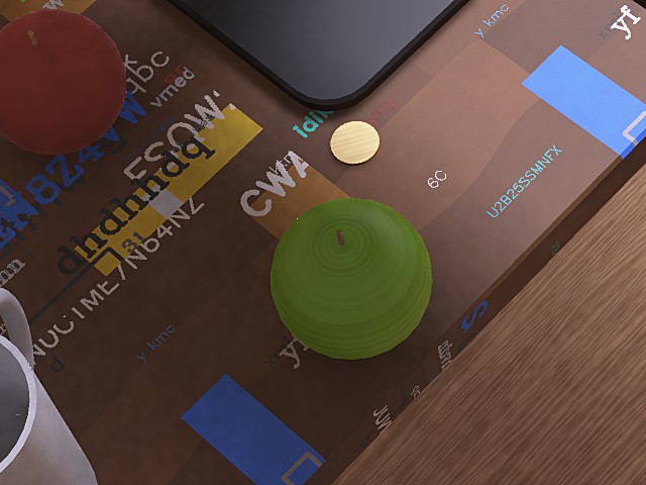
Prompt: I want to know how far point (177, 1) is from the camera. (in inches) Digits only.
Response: 41.6

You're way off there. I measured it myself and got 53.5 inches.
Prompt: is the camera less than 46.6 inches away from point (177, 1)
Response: no

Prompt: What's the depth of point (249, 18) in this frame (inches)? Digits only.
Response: 52.9

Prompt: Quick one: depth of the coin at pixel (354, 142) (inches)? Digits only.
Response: 51.1

